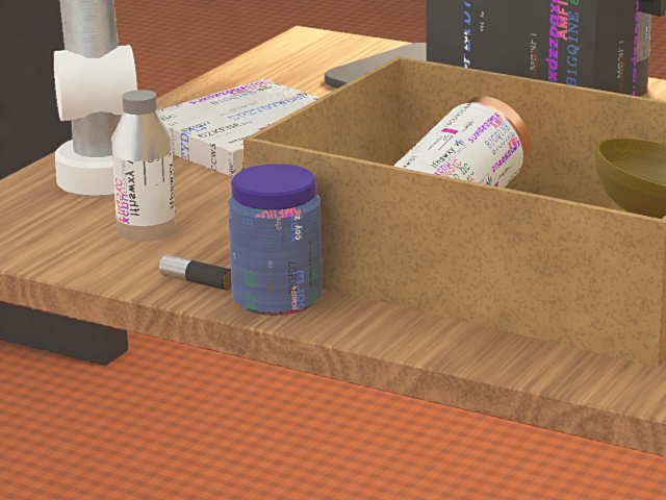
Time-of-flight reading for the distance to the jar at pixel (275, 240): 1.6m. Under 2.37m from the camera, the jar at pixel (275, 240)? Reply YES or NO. YES
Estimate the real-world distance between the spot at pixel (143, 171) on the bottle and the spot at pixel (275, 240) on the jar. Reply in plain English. Measured in 3D, the distance from the spot at pixel (143, 171) on the bottle to the spot at pixel (275, 240) on the jar is 0.2m.
